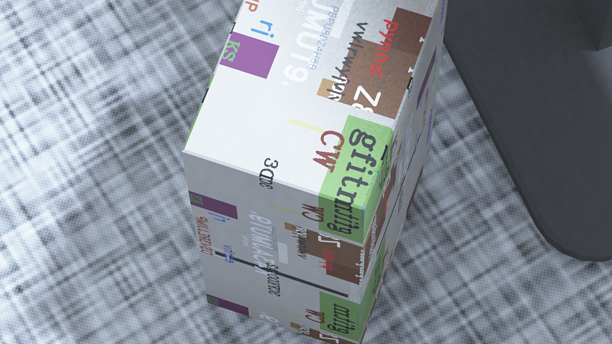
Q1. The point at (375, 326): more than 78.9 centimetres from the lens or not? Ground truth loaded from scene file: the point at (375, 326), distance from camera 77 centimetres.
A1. no

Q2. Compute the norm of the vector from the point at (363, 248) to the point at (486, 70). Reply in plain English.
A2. I get 16.1 centimetres.

